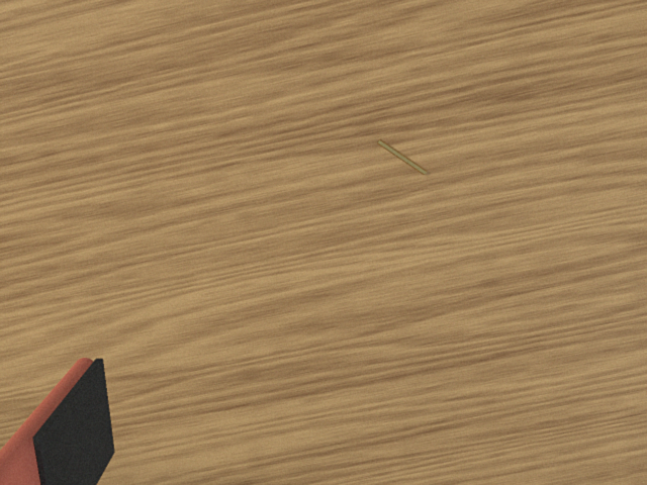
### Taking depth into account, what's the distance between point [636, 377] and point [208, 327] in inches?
12.2 inches

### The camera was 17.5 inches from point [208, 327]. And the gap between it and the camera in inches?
17.5 inches

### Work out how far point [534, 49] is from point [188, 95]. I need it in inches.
8.9 inches

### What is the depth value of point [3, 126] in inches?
15.8 inches

